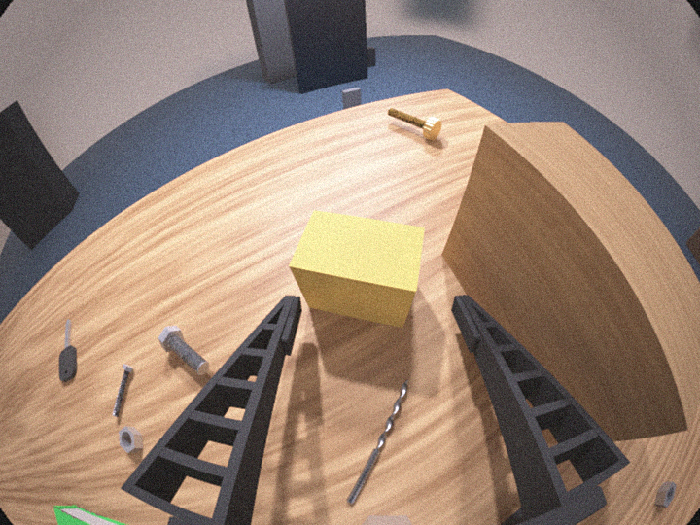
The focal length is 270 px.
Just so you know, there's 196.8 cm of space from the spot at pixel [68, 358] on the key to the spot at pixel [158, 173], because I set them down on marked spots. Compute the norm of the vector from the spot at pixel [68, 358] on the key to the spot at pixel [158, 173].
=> 196.8 cm
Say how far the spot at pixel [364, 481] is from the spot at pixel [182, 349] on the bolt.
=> around 9.8 cm
